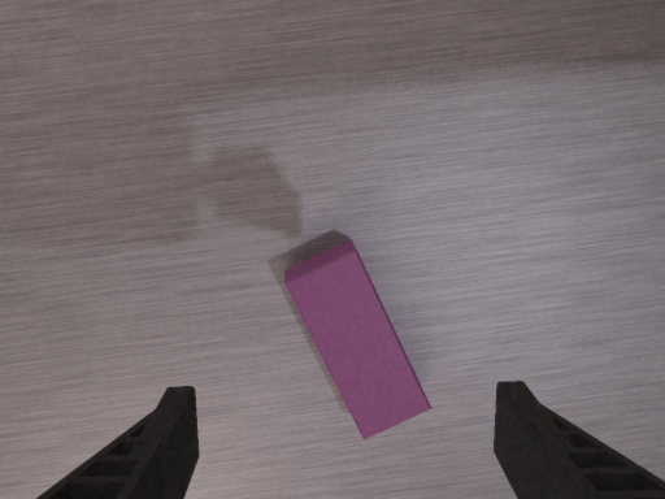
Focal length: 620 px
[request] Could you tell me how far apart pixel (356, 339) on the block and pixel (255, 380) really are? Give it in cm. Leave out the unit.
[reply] 5.7
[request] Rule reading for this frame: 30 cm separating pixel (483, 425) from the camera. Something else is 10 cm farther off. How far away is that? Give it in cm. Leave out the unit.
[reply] 40
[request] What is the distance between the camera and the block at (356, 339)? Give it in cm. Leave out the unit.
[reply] 26.3
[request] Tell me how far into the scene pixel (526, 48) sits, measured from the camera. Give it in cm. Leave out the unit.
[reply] 26.7
